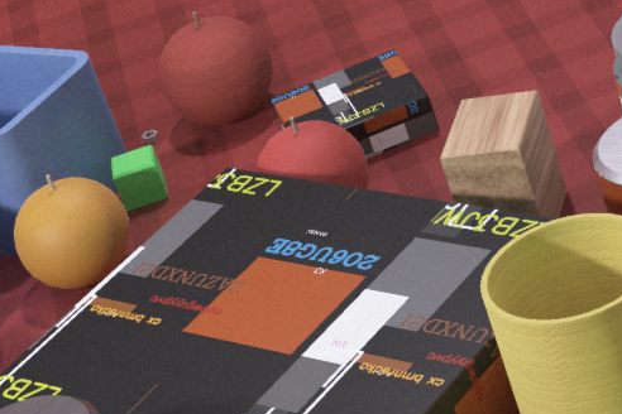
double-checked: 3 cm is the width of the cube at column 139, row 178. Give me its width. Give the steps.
Actual size = 3.0 cm (from the question)
So the width is 3.0 cm.
